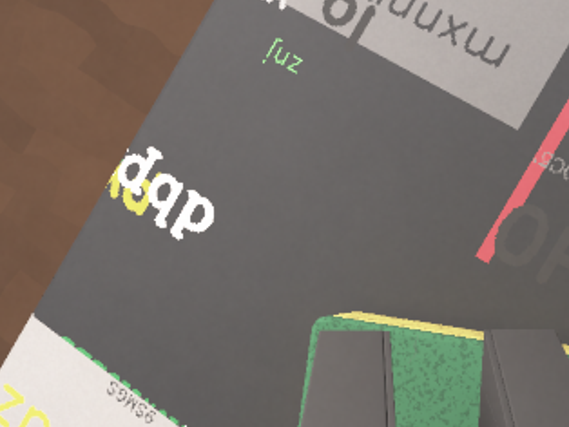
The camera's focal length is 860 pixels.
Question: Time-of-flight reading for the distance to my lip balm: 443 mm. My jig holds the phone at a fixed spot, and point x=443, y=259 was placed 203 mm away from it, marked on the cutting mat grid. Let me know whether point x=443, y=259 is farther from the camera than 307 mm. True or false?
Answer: false

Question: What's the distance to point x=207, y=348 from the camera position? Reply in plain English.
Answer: Along the camera's viewing axis, point x=207, y=348 is 221 mm out.

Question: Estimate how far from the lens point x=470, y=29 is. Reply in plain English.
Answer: Relative to the camera, point x=470, y=29 sits at a depth of 205 mm.

